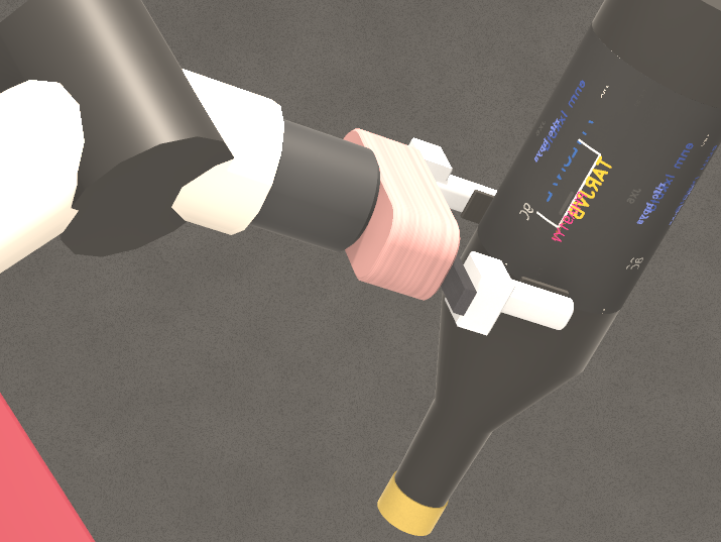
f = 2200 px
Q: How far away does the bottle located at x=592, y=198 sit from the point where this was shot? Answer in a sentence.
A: In camera coordinates, the bottle located at x=592, y=198 has a depth of 96 centimetres.
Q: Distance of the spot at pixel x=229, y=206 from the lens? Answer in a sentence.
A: Along the camera's viewing axis, the spot at pixel x=229, y=206 is 92.6 centimetres out.
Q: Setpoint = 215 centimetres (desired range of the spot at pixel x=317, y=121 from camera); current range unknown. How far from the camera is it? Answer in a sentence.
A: The z-distance from the camera to the spot at pixel x=317, y=121 is 232.3 centimetres.
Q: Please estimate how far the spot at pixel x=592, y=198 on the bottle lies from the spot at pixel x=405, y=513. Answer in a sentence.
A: The direct distance between the spot at pixel x=592, y=198 on the bottle and the spot at pixel x=405, y=513 works out to 19.4 centimetres.
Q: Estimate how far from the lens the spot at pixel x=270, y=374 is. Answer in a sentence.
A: Seen from the camera, the spot at pixel x=270, y=374 lies at a depth of 219.7 centimetres.
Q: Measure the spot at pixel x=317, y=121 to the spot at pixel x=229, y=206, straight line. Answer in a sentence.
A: Going straight from the spot at pixel x=317, y=121 to the spot at pixel x=229, y=206 covers 140.3 centimetres.
